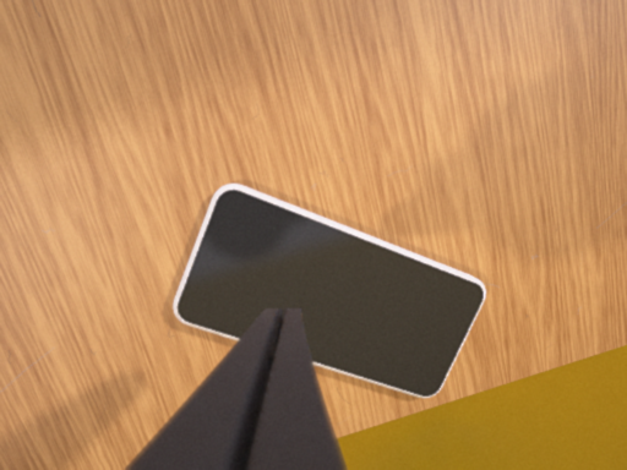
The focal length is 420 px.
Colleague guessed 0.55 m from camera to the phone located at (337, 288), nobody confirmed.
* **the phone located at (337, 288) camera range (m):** 0.196
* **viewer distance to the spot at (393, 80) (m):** 0.189
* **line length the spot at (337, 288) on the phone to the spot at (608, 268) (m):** 0.15
